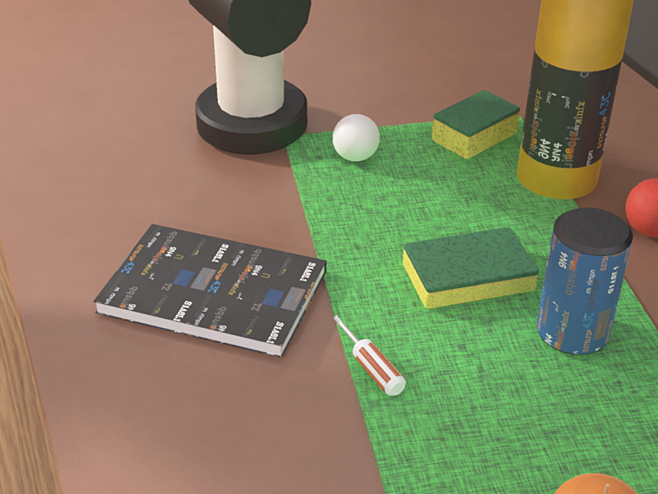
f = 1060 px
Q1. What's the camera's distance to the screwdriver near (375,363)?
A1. Depth: 92.6 cm.

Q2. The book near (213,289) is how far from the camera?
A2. Estimated at 101 cm.

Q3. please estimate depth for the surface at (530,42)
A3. Its depth is about 145.4 cm.

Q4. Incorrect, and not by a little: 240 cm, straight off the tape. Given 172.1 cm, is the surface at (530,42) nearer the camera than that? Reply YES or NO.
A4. NO.

